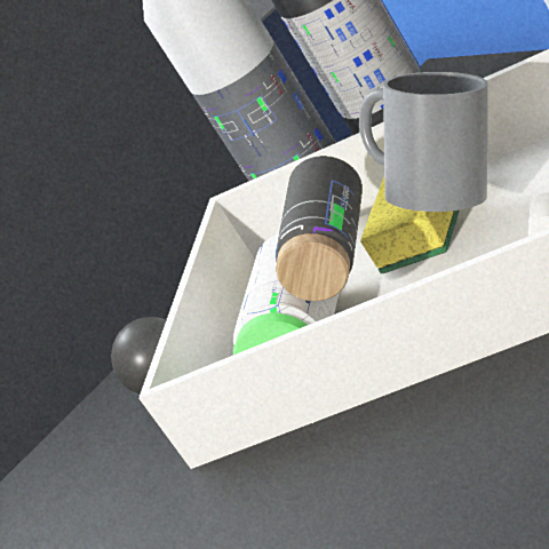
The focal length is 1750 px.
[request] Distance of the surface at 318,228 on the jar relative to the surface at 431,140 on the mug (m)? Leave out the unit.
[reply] 0.11
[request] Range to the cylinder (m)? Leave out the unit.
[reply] 1.33
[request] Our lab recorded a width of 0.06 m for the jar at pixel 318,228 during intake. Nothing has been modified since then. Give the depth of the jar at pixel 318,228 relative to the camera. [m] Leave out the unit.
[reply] 1.33
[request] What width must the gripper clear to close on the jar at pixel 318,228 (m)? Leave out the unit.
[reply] 0.06
